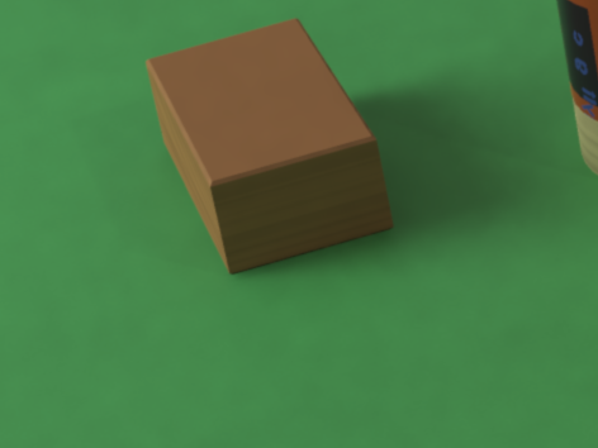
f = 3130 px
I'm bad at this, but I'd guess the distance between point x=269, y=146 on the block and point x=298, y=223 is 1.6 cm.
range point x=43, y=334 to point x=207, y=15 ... 15.4 cm
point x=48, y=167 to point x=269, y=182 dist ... 8.9 cm
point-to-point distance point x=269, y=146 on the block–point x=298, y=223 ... 1.8 cm
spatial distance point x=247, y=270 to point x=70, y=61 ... 13.2 cm
